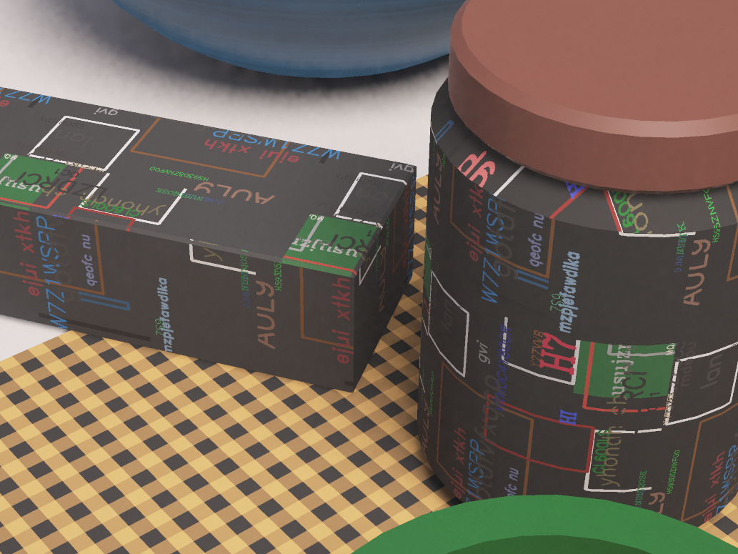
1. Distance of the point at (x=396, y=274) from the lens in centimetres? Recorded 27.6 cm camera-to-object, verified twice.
27.6 cm
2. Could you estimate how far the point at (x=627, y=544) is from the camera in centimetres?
18.9 cm
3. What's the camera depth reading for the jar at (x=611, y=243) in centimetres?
19.7 cm
